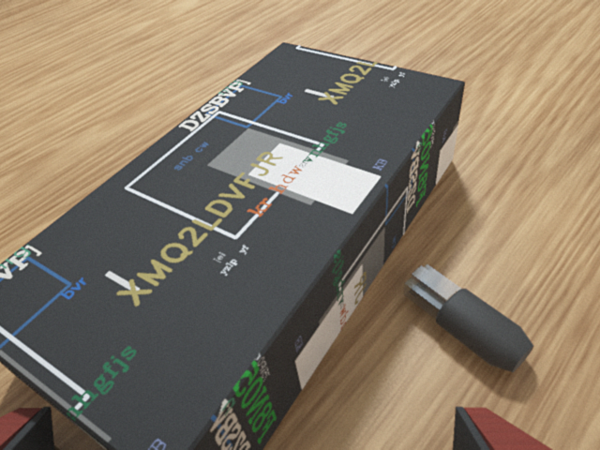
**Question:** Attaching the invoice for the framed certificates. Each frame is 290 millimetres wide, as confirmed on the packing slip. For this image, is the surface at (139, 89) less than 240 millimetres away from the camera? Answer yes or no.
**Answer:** No

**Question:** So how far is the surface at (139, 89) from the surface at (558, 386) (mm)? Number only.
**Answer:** 260

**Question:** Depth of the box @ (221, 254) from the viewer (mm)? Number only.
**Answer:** 139

